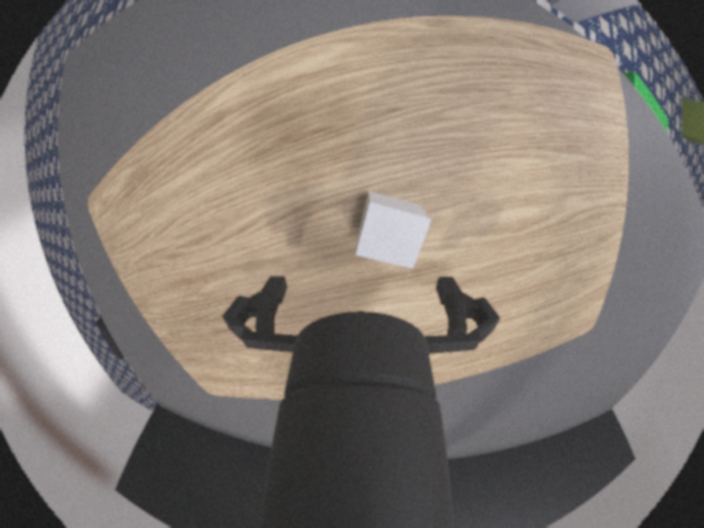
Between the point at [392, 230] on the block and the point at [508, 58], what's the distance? They're about 14.8cm apart.
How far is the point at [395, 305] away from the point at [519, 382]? It's about 24.2cm.
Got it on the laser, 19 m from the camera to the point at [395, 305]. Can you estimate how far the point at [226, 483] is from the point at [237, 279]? I'd say 47.4cm.
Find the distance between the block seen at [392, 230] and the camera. Depth: 12.7cm.
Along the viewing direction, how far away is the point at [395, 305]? It looks closer to 18.9cm, so I'd double-check that 19 m.
